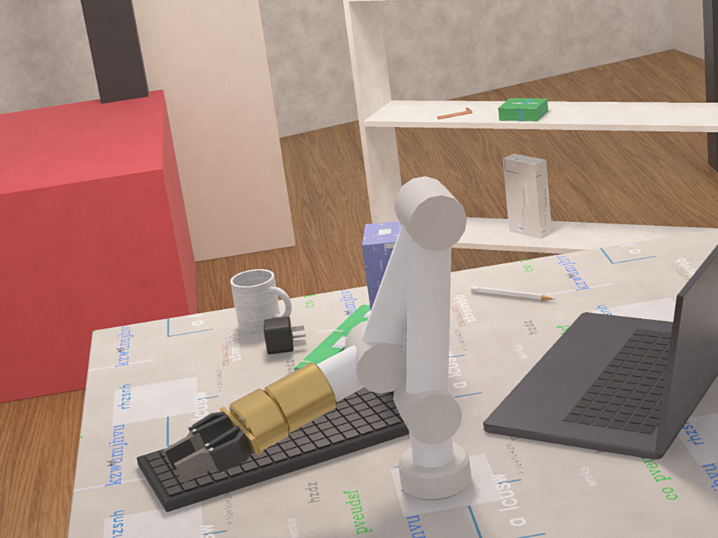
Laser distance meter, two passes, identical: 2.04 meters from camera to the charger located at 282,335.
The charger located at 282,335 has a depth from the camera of 2.04 meters.
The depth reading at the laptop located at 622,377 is 1.83 meters.
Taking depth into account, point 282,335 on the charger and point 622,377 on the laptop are 0.49 meters apart.
